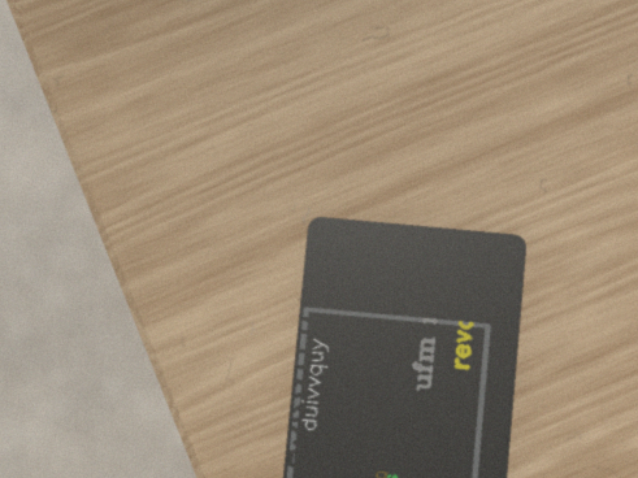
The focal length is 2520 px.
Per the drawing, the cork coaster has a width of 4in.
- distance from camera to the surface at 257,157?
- ~25in
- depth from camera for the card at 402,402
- ~24in
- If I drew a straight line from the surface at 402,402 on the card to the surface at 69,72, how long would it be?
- ~5in
